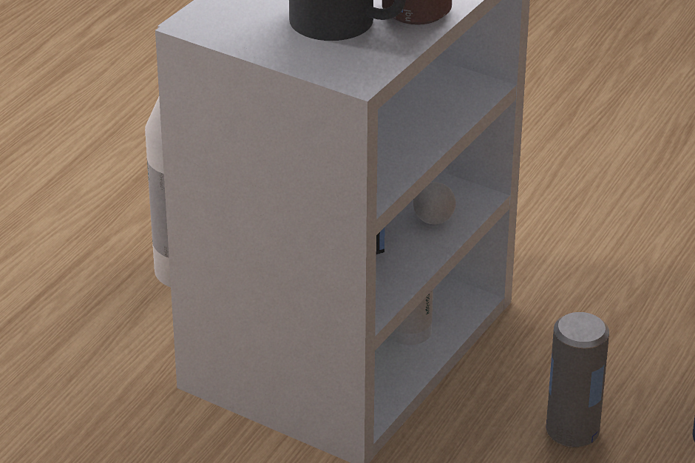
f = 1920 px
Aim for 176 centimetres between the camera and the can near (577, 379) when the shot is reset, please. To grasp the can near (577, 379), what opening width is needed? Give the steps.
Distance ~ 185.1 cm
Endpoints: (550, 377), (604, 381)
Size in pixels = sqrt((604 - 550)**2 + (381 - 377)**2) = 54 px
Real size = distance * size in pixels / focal length = 185.1 * 54 / 1920 = 5.2 cm
